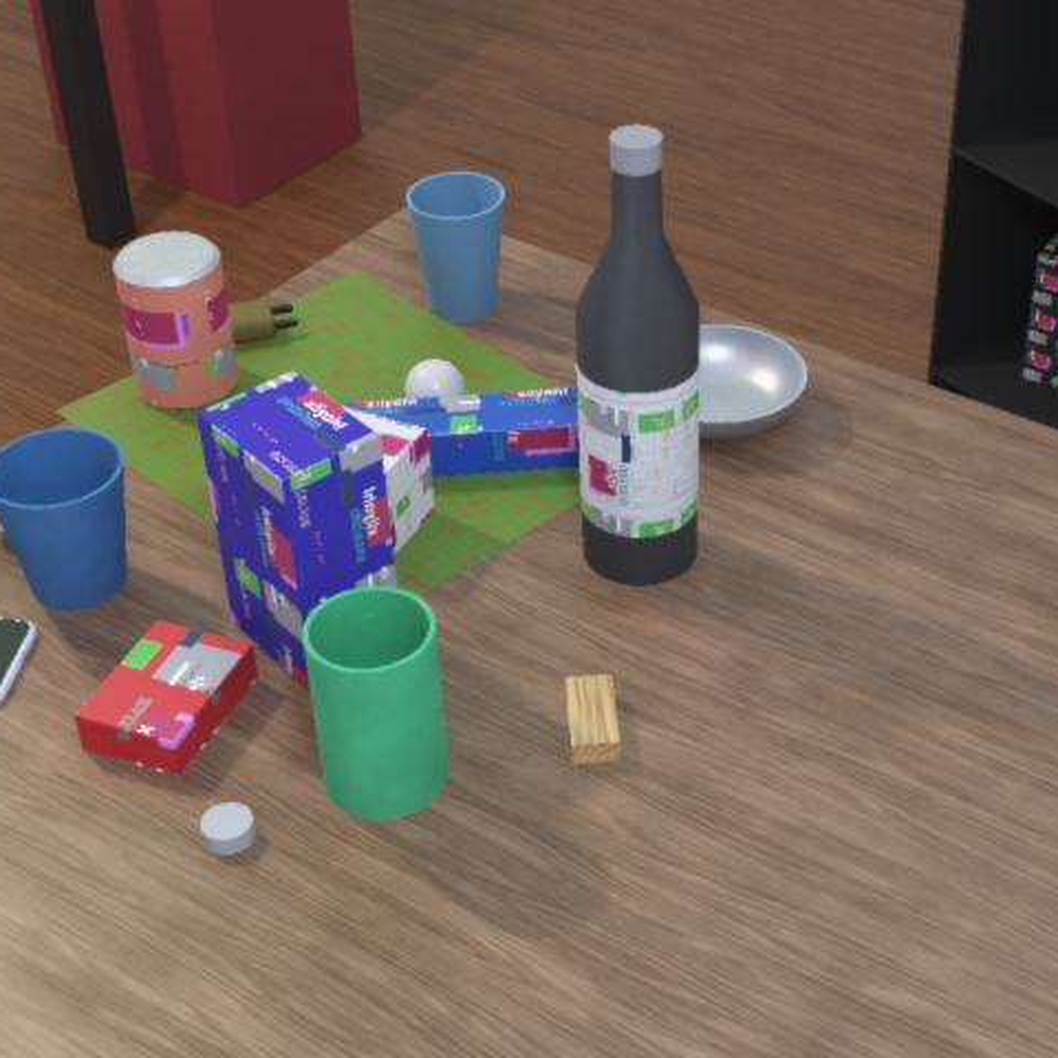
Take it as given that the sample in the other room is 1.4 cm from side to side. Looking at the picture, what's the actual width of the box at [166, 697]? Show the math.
Distance ≈ 119.6 cm
Endpoints: (117, 759), (214, 635)
Size in pixels = √((214 − 117)² + (759 − 635)²) = 157 px
Focal length ≈ 2020 px
Real size = distance × size in pixels ÷ focal length = 119.6 × 157 ÷ 2020 = 9.3 cm
